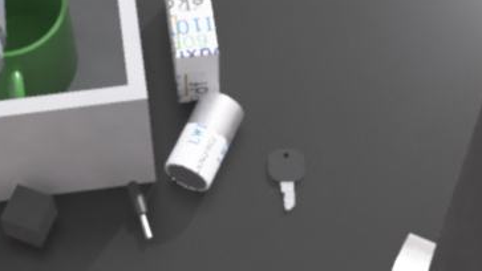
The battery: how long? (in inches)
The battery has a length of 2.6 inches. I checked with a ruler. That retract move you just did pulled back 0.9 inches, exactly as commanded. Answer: The stated value is 2.6 inches.
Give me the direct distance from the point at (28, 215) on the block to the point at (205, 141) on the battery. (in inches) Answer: It comes to 5 inches.
